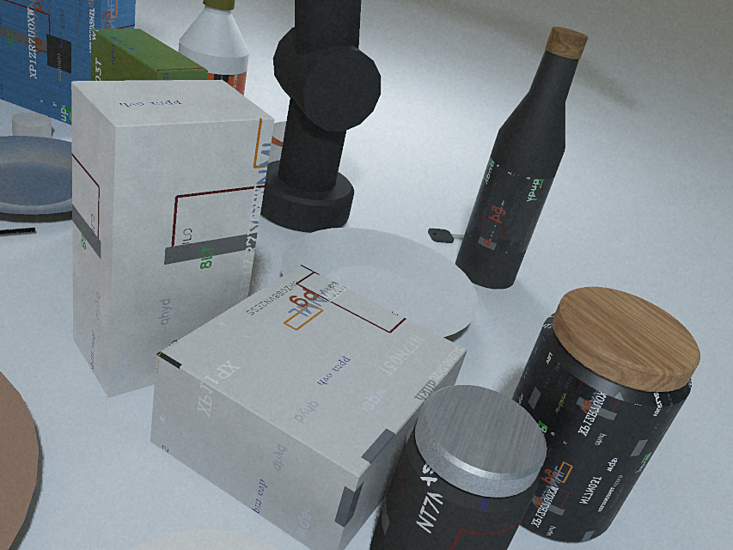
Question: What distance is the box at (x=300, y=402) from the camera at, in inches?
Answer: 14.5

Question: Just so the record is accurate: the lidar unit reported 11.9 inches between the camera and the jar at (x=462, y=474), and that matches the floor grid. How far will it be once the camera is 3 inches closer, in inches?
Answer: 8.9

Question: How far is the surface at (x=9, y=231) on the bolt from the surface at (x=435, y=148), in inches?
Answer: 21.9

